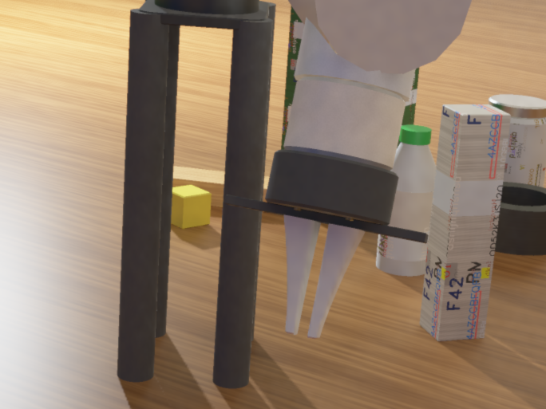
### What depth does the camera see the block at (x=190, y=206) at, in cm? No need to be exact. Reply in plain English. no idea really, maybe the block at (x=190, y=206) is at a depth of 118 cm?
Depth: 133 cm.

